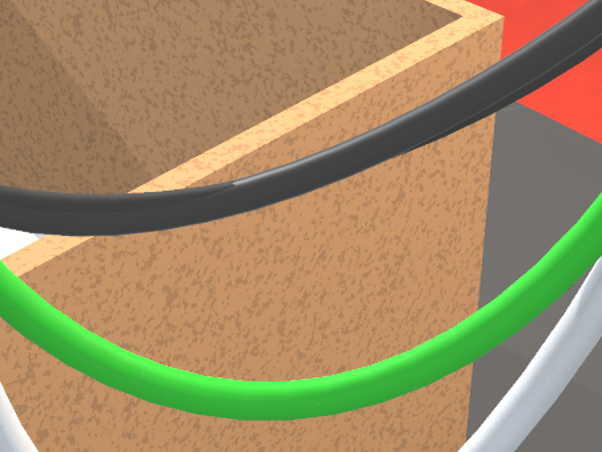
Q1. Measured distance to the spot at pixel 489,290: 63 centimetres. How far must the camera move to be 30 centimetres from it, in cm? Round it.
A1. 33

